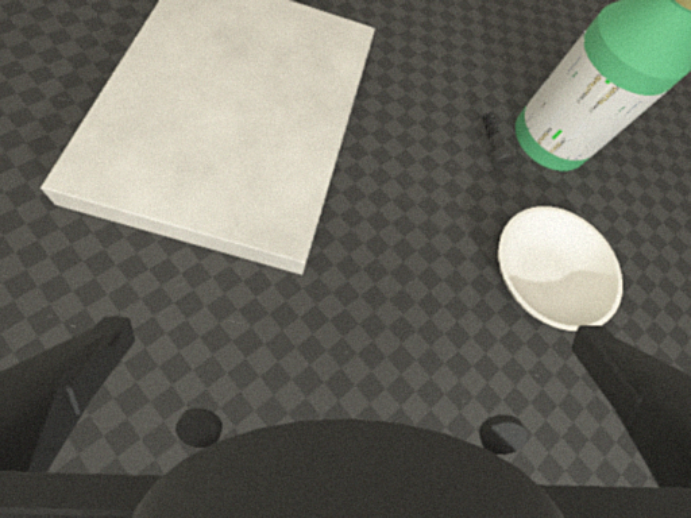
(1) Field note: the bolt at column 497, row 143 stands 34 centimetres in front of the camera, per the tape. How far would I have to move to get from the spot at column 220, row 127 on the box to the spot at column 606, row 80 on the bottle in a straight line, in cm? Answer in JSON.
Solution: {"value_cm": 25.5}
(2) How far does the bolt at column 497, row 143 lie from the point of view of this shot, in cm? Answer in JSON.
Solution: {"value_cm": 34}
